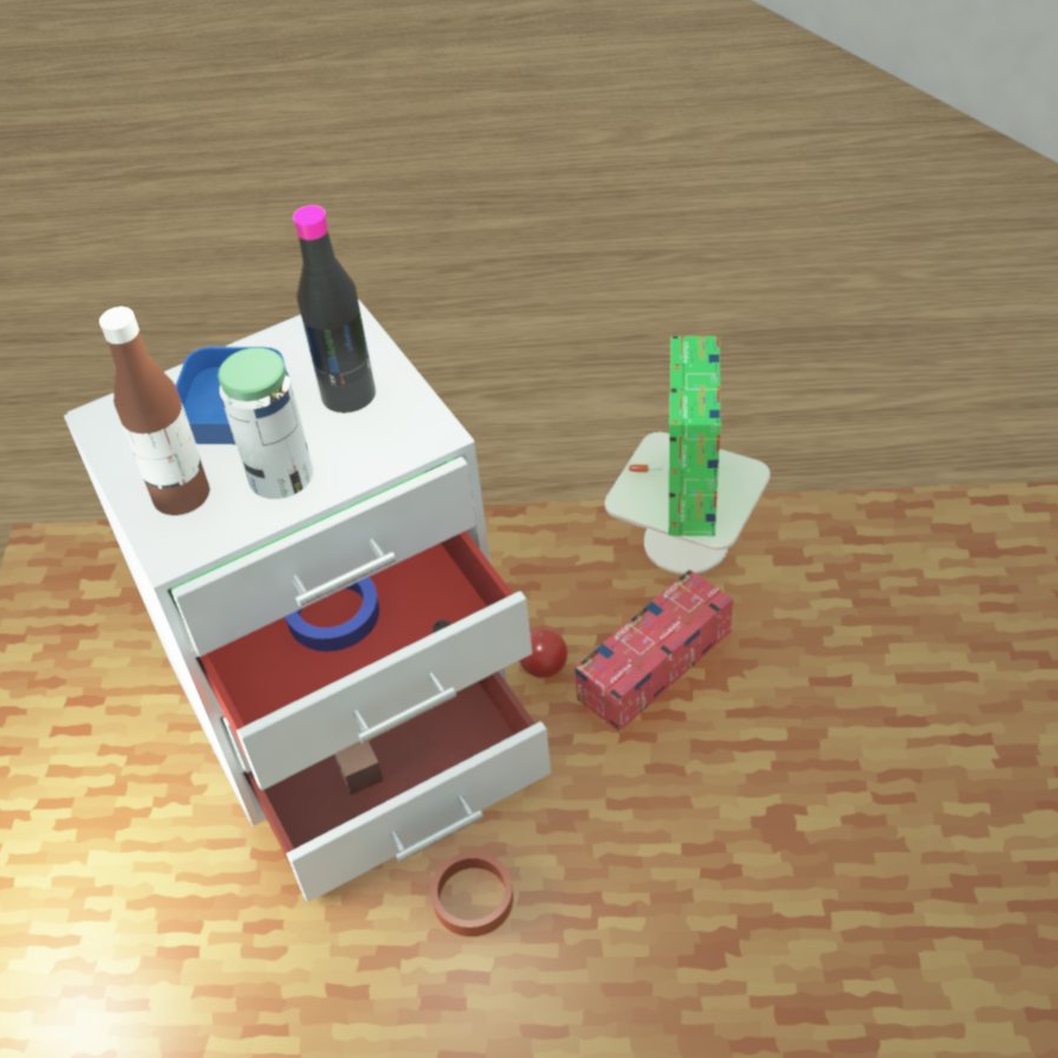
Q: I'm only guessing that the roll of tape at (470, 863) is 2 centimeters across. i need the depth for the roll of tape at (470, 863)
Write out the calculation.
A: Real size ≈ 9.5 cm
Opposite edges: (430, 894), (512, 894)
Apparent size = 512 - 430 = 82 px
Focal length ≈ 1410 px
Distance from the camera = focal length * real size / apparent size = 1410 * 9.5 / 82 = 163.4 cm
